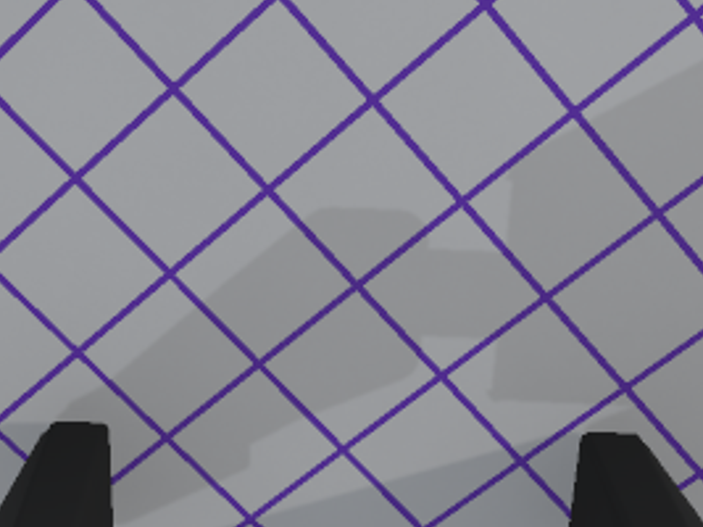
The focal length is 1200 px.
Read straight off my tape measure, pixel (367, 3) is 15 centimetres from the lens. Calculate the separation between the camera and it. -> 15 centimetres.
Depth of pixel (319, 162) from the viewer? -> 15.7 centimetres.
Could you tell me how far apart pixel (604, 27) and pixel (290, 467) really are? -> 7.4 centimetres.
